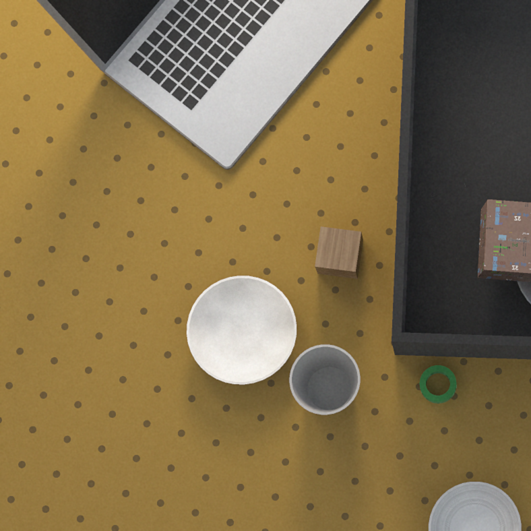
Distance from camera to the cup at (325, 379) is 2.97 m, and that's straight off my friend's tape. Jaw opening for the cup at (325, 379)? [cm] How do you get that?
Distance ≈ 297.0 cm, as given
Edge pixels: (290, 379), (359, 379)
Span in pixels = 359 − 290 = 69 px
Focal length ≈ 2290 px
Real span = distance × span in pixels / focal length = 297.0 × 69 / 2290 = 8.9 cm
